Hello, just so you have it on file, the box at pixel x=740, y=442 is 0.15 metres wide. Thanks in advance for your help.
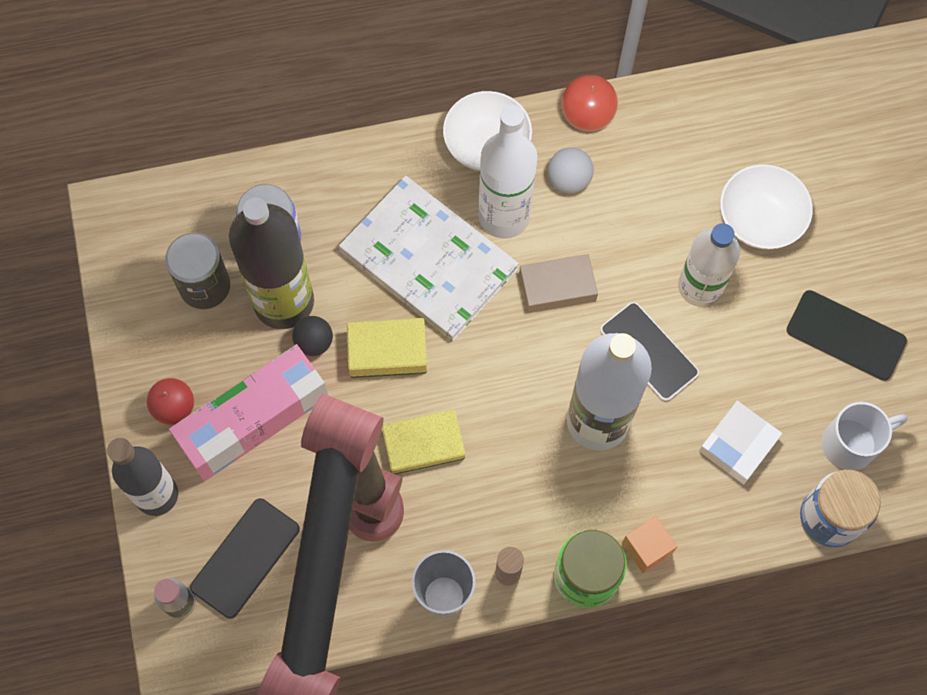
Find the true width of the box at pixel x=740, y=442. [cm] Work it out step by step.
True size = 15.0 cm (as stated)
There's nothing to calculate: the width is 15.0 cm.
